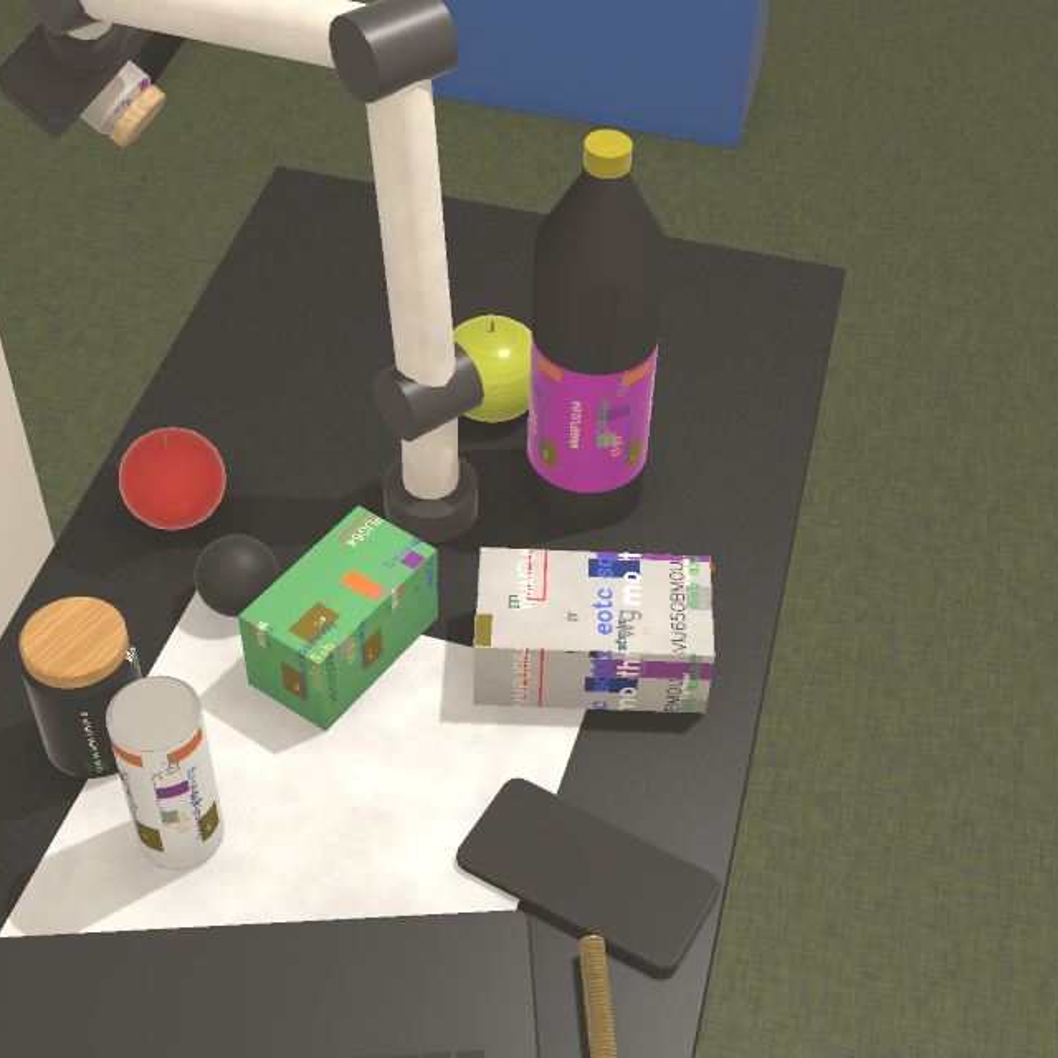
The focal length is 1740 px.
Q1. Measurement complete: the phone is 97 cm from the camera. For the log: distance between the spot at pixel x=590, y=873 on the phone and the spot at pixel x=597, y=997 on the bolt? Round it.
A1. 8 cm

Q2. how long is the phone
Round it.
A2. 14 cm

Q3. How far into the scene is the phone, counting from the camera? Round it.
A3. 97 cm

